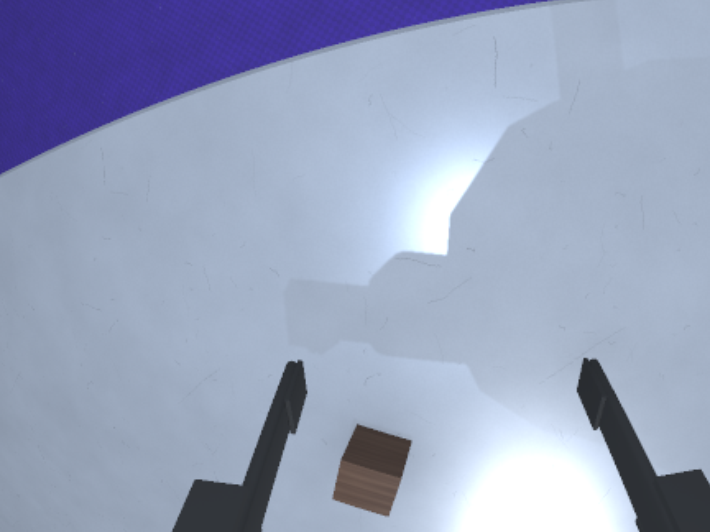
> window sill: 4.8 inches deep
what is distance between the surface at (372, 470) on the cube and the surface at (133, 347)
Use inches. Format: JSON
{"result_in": 4.9}
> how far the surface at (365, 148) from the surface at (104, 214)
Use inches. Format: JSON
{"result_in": 4.8}
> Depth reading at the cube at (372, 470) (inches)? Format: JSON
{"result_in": 6.7}
